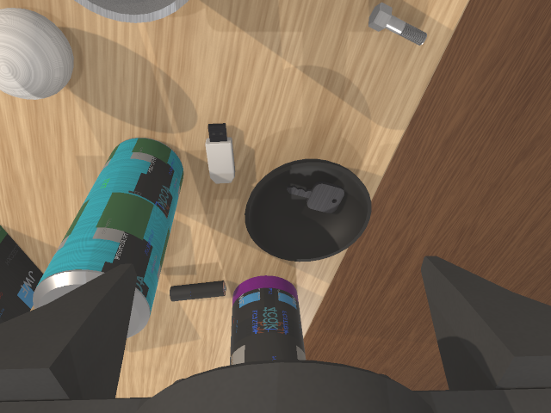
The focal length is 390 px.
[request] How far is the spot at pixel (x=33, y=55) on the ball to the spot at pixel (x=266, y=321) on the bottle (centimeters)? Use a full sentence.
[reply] In the real scene, the spot at pixel (x=33, y=55) on the ball and the spot at pixel (x=266, y=321) on the bottle are separated by 24.5 centimetres, point to point.
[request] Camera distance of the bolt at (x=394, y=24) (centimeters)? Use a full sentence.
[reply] In camera coordinates, the bolt at (x=394, y=24) has a depth of 23 centimetres.
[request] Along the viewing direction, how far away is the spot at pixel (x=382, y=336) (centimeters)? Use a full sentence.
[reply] The camera sees the spot at pixel (x=382, y=336) at a depth of 205.1 centimetres.
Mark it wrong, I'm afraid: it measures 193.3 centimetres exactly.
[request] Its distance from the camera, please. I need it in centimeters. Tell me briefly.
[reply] The spot at pixel (x=382, y=336) sits 193.3 centimetres from the camera.
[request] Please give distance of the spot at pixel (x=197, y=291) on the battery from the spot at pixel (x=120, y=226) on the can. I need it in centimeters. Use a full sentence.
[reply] Going straight from the spot at pixel (x=197, y=291) on the battery to the spot at pixel (x=120, y=226) on the can covers 16.4 centimetres.
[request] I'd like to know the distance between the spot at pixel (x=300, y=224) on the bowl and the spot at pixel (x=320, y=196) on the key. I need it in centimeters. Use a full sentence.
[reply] Taking depth into account, the spot at pixel (x=300, y=224) on the bowl and the spot at pixel (x=320, y=196) on the key are 3.3 centimetres apart.
